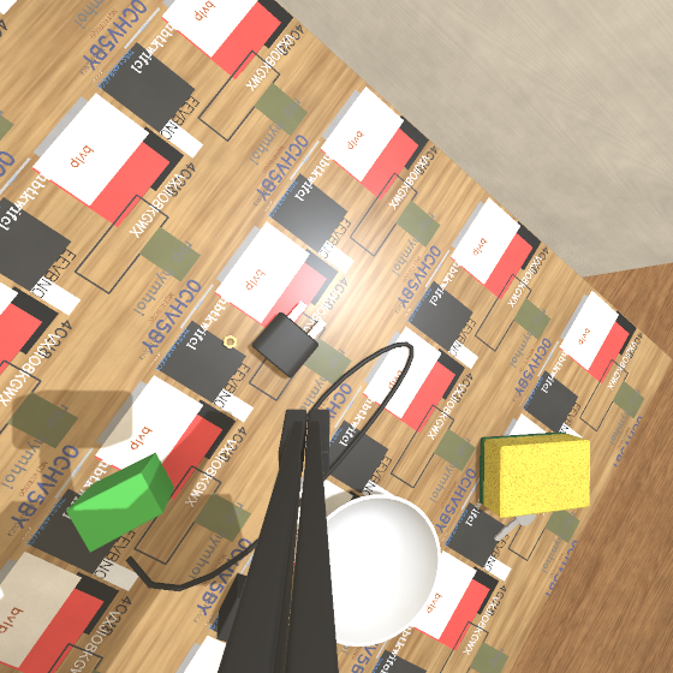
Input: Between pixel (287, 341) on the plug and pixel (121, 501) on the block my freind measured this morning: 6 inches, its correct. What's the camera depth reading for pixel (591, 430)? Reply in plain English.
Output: The depth of pixel (591, 430) is 15 inches.
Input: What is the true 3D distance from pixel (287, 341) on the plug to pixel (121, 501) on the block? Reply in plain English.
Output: The Euclidean distance from pixel (287, 341) on the plug to pixel (121, 501) on the block measures 6 inches.
